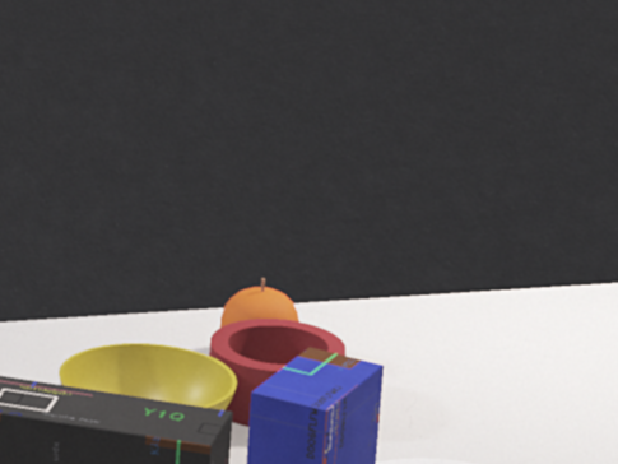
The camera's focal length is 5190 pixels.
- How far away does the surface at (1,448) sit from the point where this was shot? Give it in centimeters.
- 334 cm
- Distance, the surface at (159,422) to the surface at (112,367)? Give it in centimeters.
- 54 cm
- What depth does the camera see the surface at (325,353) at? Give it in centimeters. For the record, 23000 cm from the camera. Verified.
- I think there's been a mix-up: it looks like 360 cm, not 23000 cm.
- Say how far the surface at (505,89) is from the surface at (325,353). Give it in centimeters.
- 359 cm
